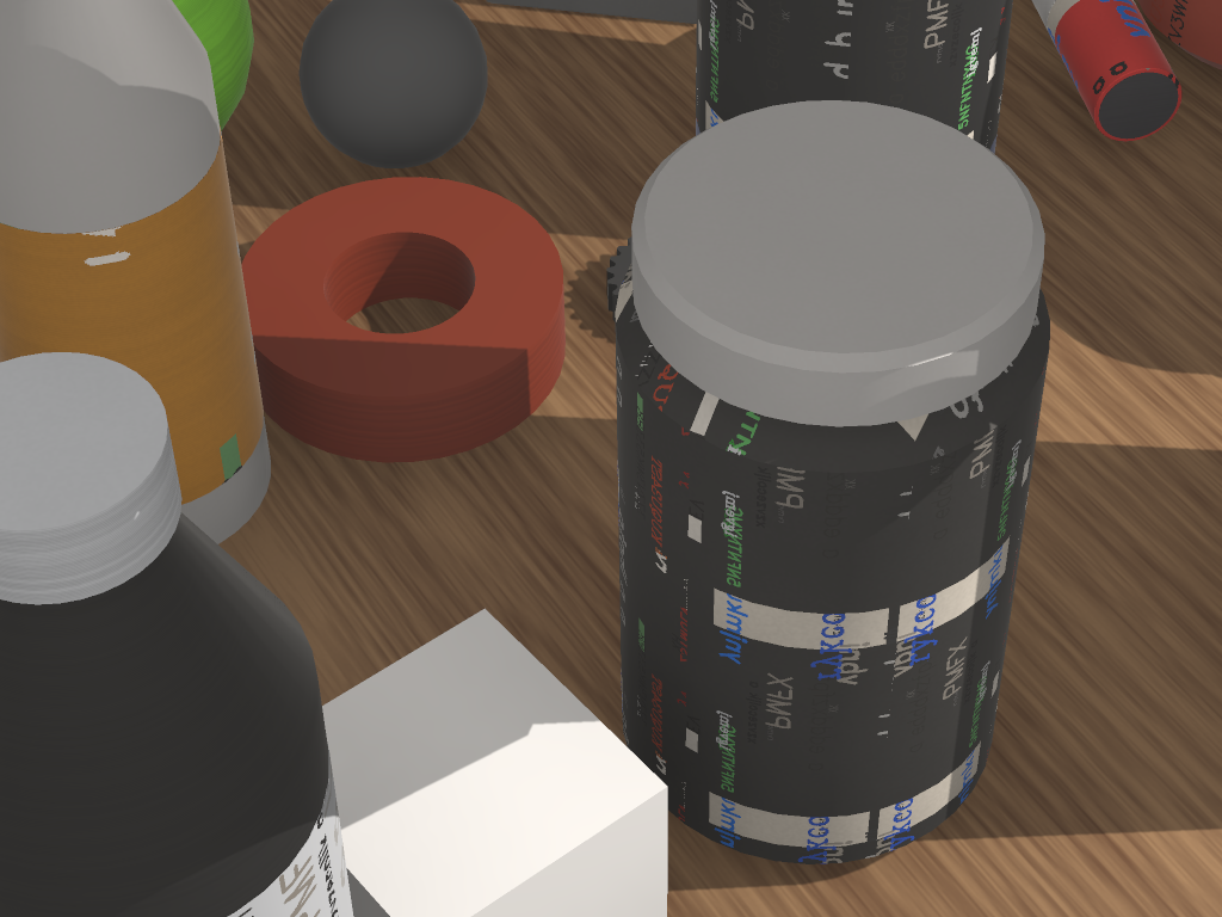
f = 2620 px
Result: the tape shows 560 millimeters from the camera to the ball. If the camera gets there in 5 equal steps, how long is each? 112 millimeters.
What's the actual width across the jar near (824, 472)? Approx. 64 millimeters.
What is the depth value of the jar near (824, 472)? Approx. 380 millimeters.
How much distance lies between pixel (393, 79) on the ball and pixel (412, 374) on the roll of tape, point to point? Approx. 78 millimeters.
